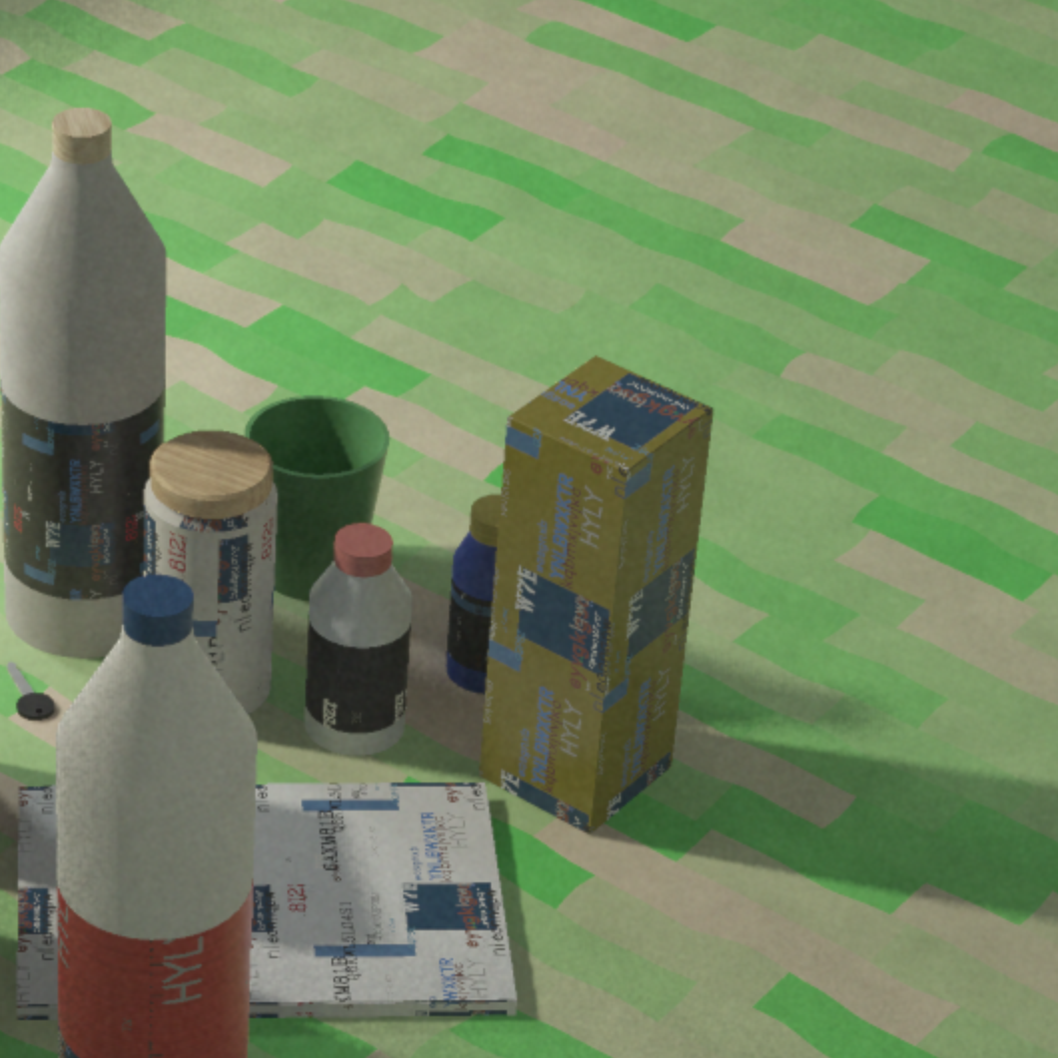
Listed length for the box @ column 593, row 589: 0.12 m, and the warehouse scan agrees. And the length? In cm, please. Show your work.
Real size ≈ 12.0 cm (from the question)
No estimate is needed, so the answer is 12.0 cm.
